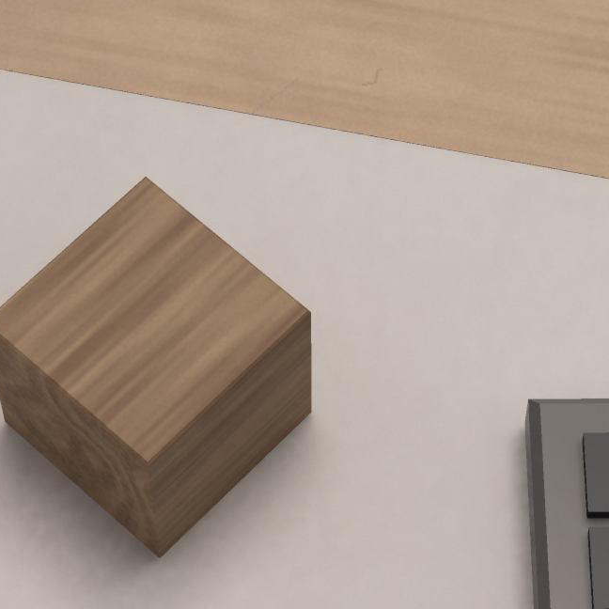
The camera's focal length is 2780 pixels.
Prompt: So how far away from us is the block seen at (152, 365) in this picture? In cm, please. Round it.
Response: 50 centimeters

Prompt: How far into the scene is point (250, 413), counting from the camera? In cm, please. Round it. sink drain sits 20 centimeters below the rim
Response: 51 centimeters

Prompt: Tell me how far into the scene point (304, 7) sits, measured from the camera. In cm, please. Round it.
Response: 58 centimeters

